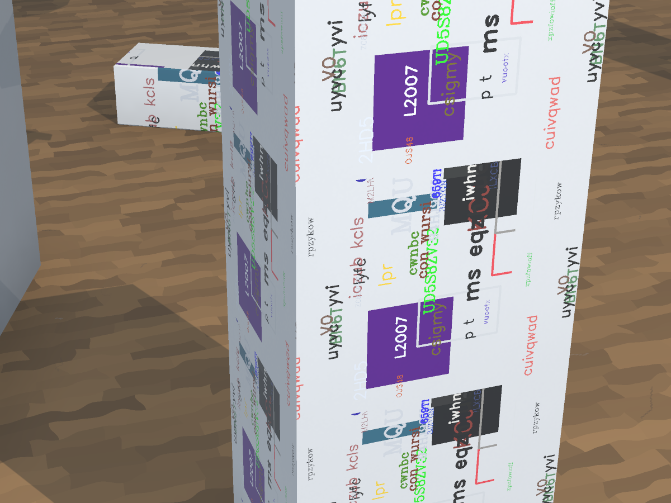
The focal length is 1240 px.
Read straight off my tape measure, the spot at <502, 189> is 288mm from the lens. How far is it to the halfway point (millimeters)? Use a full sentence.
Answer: Going by the figure you gave, it's 144mm.
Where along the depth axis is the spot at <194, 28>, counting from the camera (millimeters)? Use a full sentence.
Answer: The distance between the lens and the spot at <194, 28> is 893mm.
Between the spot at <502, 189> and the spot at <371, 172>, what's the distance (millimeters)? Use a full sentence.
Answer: The 3D distance between the spot at <502, 189> and the spot at <371, 172> comes to 34mm.
